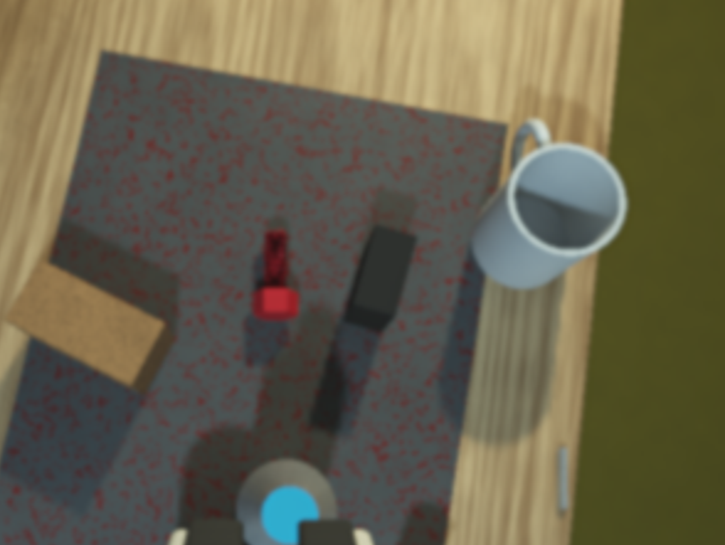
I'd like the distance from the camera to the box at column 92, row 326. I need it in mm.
526
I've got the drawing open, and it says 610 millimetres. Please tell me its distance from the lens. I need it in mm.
610
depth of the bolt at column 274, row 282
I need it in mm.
694
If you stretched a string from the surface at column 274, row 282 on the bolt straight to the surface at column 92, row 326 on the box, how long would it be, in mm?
170
